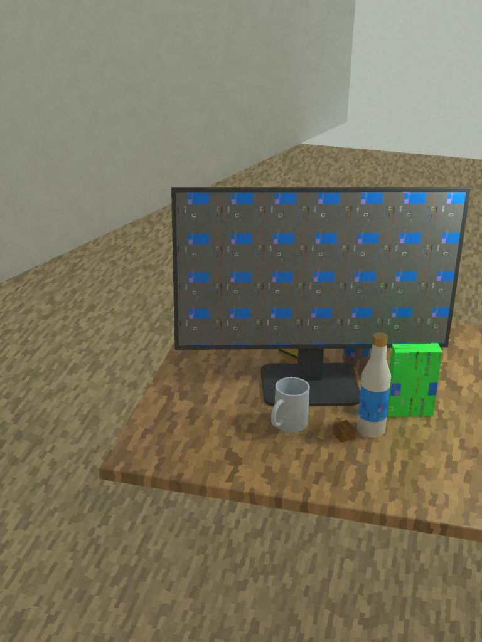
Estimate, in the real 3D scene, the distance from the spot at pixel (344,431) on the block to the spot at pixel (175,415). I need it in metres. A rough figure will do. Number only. 0.4
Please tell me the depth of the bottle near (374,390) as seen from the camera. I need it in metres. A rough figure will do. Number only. 1.9
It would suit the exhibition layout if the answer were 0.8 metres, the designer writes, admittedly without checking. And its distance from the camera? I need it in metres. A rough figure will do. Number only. 1.9
